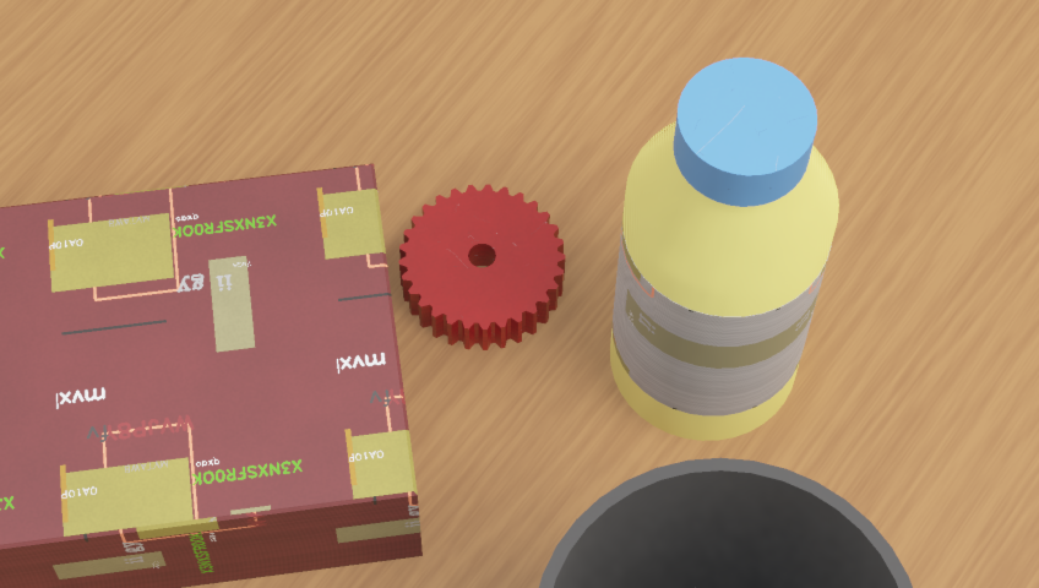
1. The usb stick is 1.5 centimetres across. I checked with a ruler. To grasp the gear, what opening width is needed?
Approx. 4 centimetres.
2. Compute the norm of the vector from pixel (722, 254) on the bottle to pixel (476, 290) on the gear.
Approx. 10 centimetres.
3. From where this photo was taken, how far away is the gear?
Approx. 57 centimetres.
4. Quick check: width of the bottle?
Approx. 5 centimetres.
